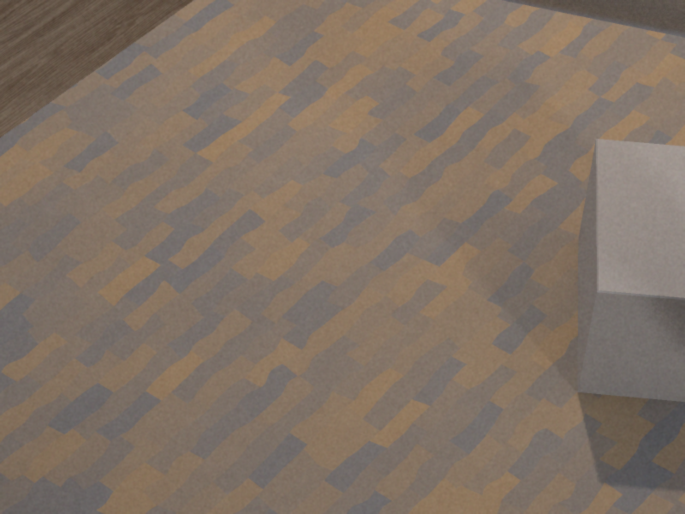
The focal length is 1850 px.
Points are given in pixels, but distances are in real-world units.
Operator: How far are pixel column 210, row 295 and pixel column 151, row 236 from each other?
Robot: approximately 62 millimetres
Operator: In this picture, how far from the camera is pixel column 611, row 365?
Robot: approximately 1032 millimetres
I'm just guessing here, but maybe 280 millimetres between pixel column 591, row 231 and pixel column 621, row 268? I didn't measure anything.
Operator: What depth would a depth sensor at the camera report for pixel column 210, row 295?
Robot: approximately 1094 millimetres
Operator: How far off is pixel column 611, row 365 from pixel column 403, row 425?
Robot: approximately 121 millimetres
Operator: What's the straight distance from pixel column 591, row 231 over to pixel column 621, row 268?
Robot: approximately 56 millimetres
